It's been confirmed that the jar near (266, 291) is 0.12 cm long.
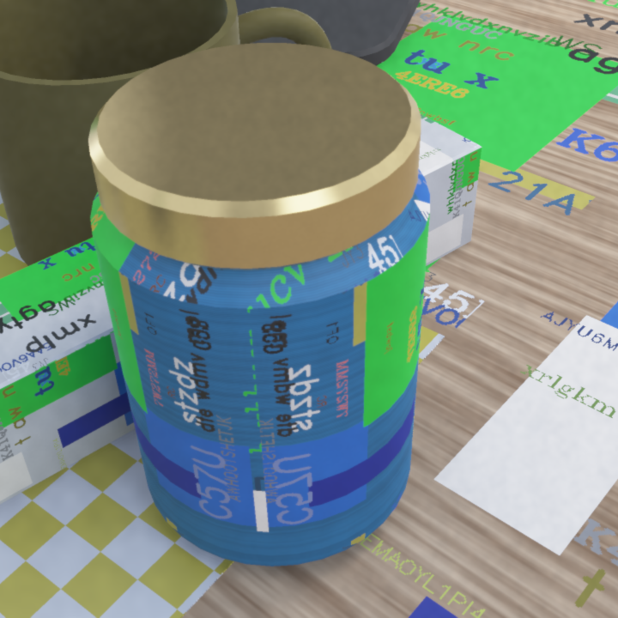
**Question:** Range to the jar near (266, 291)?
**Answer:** 0.166 m.

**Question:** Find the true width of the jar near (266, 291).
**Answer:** 0.064 m.

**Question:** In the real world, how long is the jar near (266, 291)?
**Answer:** About 0.119 m, going by the photo. Is 0.12 cm a typo?

